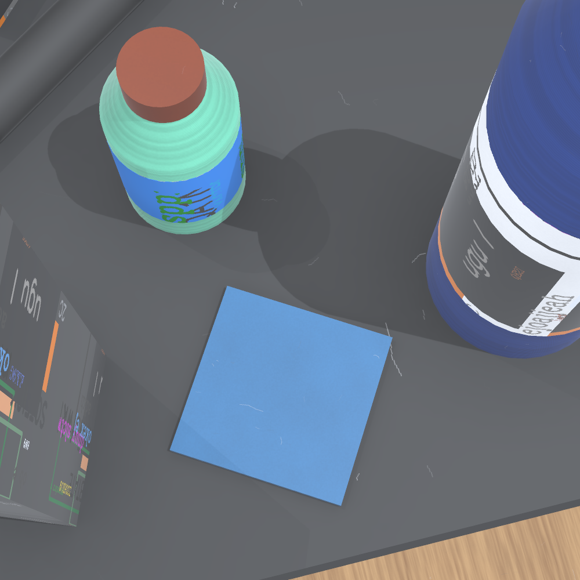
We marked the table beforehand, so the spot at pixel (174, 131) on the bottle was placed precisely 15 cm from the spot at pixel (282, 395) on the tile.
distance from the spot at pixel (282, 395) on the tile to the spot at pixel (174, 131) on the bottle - 15 cm
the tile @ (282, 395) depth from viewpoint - 58 cm
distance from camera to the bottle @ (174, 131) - 51 cm
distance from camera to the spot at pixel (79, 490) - 56 cm
